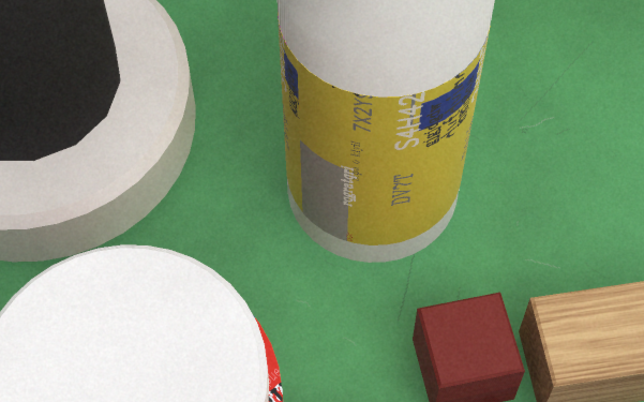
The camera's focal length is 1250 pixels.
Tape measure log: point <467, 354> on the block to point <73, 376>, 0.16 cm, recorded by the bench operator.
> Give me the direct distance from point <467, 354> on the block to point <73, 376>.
About 0.164 m, going by the photo. Is 0.16 cm a typo?
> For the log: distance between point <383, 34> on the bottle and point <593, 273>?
~0.168 m.
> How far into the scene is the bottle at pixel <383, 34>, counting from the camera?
~0.365 m.
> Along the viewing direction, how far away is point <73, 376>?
~0.32 m.
